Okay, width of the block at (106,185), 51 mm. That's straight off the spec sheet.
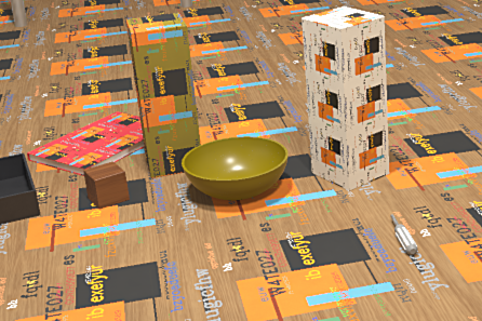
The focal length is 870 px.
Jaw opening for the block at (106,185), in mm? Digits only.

51

